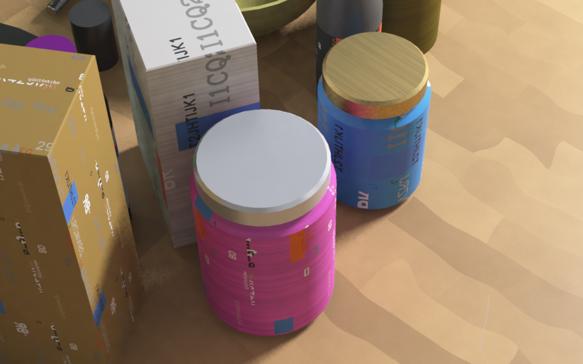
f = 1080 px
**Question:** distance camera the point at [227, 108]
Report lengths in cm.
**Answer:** About 61.2 cm.

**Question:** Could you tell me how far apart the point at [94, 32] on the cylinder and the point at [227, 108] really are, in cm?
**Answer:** About 19.7 cm.

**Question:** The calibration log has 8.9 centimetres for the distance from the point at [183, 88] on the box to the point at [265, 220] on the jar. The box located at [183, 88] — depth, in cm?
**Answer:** About 59.2 cm.

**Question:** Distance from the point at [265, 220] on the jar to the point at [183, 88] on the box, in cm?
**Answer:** 8.9 cm.

